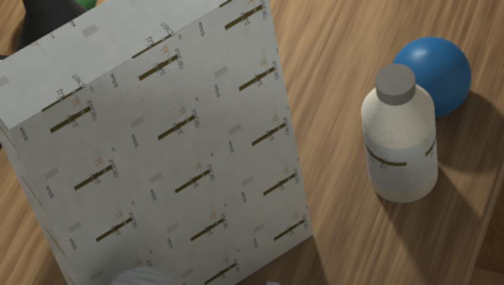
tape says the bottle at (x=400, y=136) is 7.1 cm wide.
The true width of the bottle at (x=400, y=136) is 7.1 cm.
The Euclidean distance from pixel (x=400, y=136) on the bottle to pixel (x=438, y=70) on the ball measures 12.1 cm.
